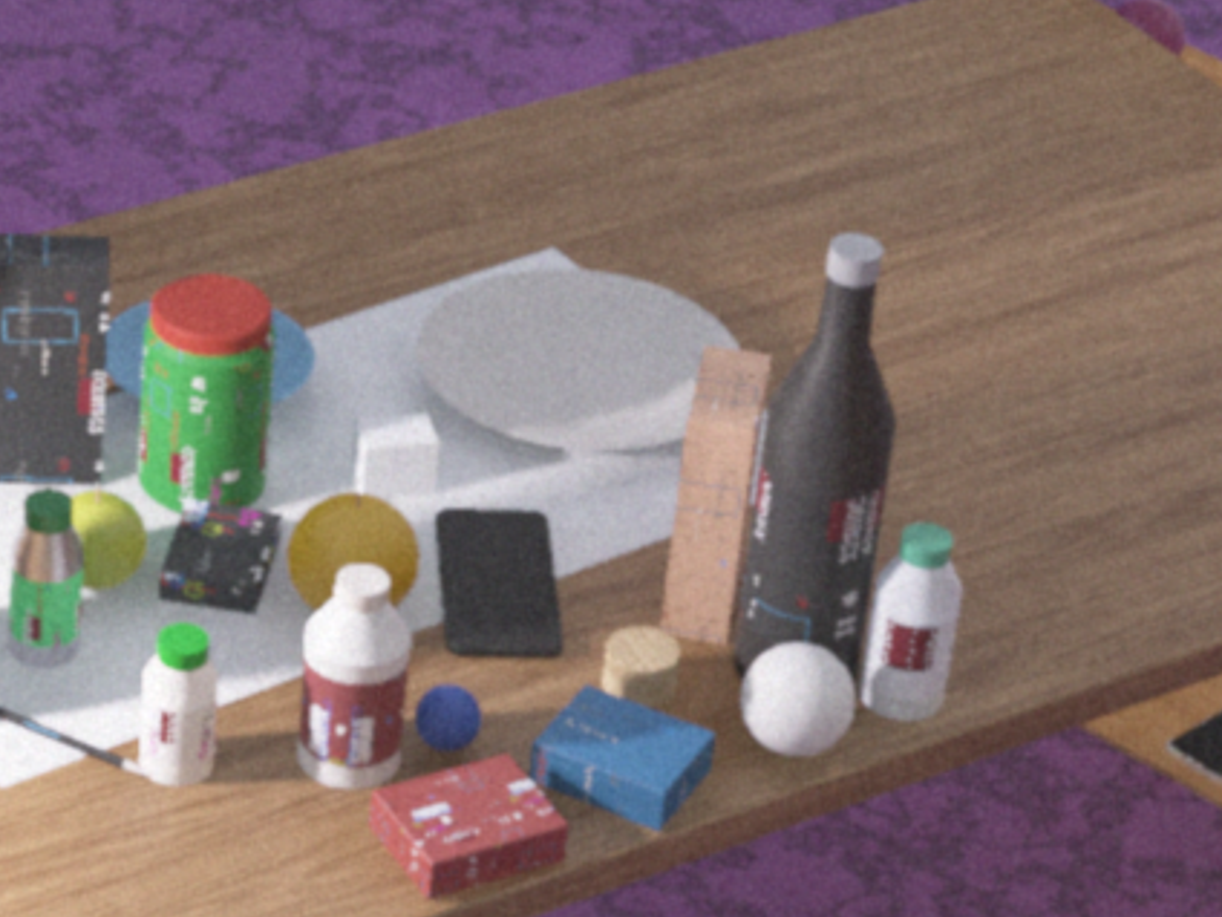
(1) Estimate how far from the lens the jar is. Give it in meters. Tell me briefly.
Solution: The jar has a depth from the camera of 2.94 m.
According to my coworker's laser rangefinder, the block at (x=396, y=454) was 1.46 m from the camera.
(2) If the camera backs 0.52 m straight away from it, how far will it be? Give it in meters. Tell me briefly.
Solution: It works out to 1.98 m.
